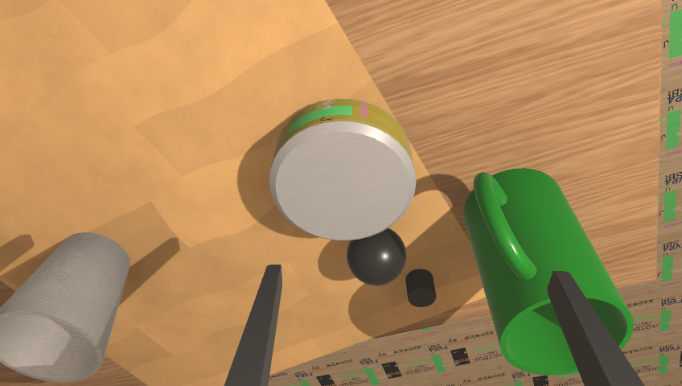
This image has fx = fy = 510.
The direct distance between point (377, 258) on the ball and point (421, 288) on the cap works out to 5.9 centimetres.
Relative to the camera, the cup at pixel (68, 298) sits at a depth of 30.8 centimetres.
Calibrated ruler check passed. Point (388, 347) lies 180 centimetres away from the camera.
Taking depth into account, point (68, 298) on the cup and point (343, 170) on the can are 18.7 centimetres apart.
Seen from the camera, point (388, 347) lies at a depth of 180 centimetres.
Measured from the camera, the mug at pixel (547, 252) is 26.8 centimetres away.
